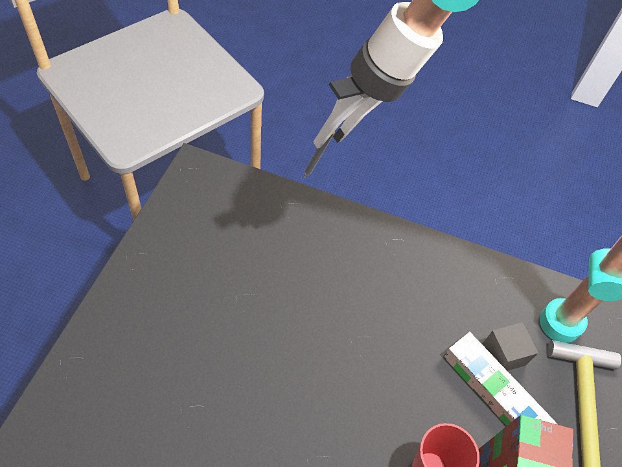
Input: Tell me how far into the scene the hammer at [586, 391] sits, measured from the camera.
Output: 982 millimetres.
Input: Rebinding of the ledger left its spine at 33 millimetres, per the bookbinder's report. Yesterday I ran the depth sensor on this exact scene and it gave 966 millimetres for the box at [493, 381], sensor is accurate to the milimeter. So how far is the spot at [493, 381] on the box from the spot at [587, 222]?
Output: 1255 millimetres.
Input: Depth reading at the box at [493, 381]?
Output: 966 millimetres.
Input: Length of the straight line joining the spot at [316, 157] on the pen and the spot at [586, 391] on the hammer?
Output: 564 millimetres.
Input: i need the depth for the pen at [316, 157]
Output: 866 millimetres.
